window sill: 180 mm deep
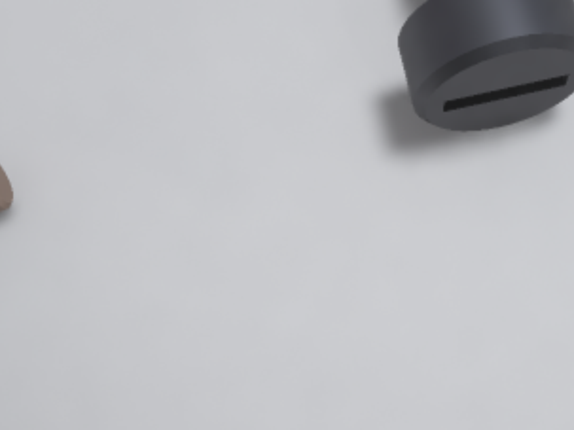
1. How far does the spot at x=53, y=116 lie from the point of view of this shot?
about 194 mm
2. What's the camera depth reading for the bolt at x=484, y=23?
about 141 mm
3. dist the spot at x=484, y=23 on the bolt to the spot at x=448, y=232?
about 48 mm
